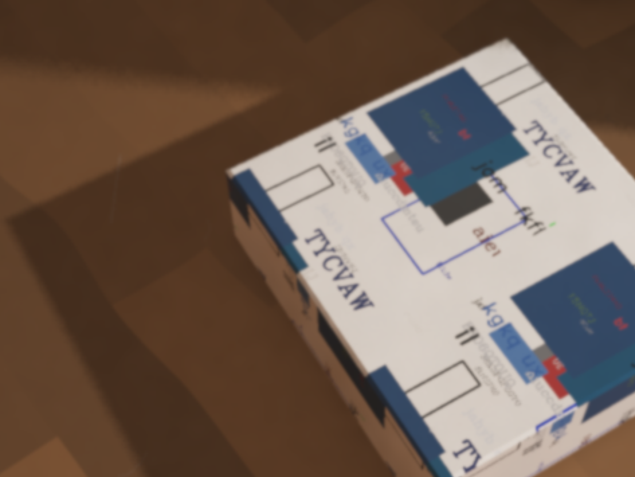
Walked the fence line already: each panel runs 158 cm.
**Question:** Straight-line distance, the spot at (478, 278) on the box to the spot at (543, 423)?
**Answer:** 3.3 cm

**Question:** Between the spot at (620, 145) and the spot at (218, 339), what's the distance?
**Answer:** 10.8 cm

